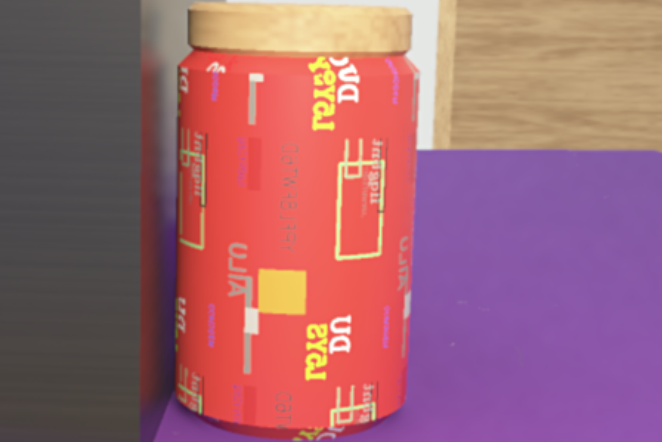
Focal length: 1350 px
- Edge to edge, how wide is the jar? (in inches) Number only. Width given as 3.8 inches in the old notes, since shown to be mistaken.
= 3
